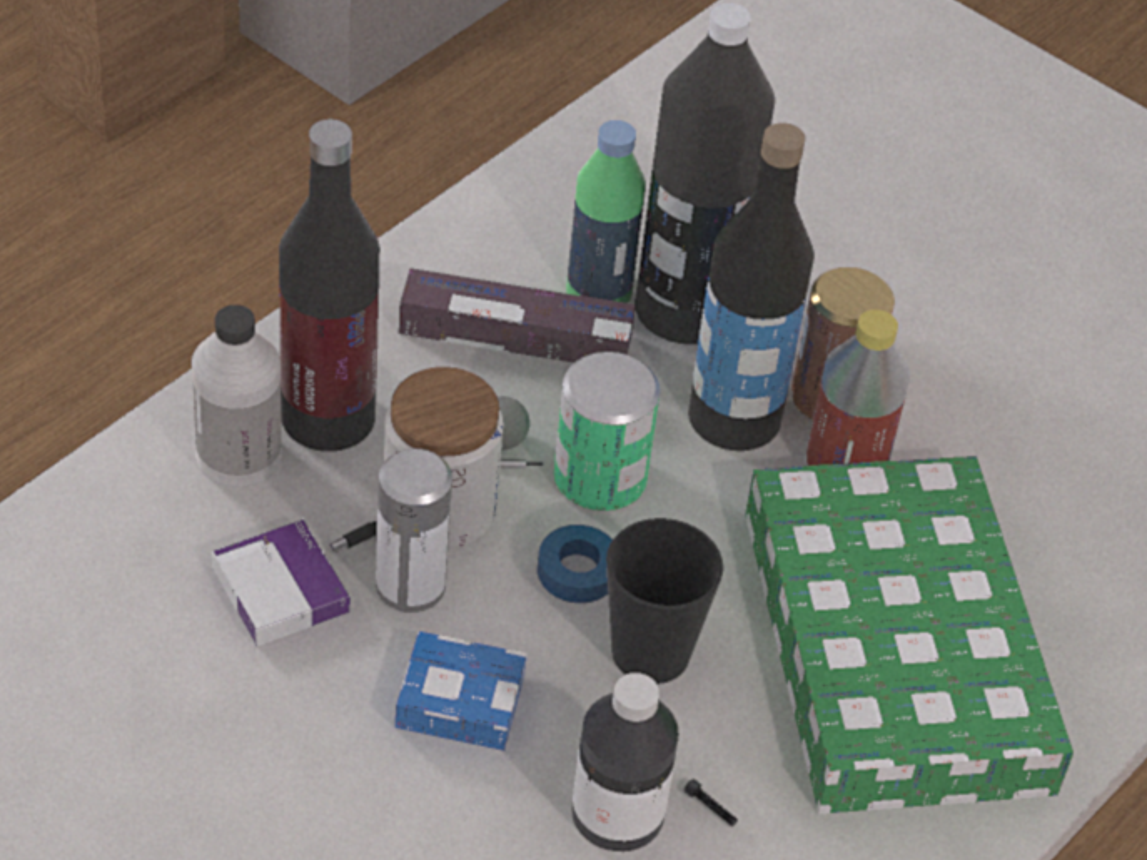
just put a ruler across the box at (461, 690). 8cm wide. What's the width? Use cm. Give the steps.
Real size = 8.0 cm (from the question)
Answer: 8.0 cm
